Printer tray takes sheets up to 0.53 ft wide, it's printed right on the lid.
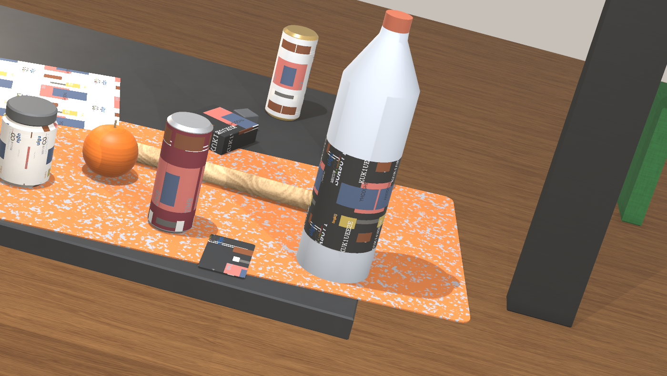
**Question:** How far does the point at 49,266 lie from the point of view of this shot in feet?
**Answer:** roughly 10.2 ft

